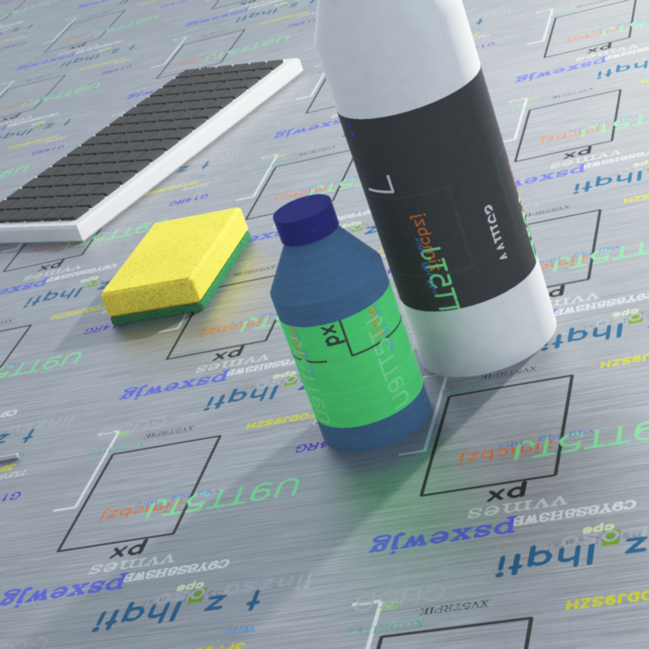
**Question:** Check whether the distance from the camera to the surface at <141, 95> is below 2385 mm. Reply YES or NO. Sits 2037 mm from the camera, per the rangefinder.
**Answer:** YES

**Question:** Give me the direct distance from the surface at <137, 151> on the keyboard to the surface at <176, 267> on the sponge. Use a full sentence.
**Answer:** The segment joining the surface at <137, 151> on the keyboard and the surface at <176, 267> on the sponge has a length of 373 mm.

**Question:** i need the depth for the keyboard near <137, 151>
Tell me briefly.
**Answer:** The camera depth at the keyboard near <137, 151> is 1777 mm.

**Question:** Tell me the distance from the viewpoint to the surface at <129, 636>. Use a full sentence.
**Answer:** The z-distance from the camera to the surface at <129, 636> is 1026 mm.

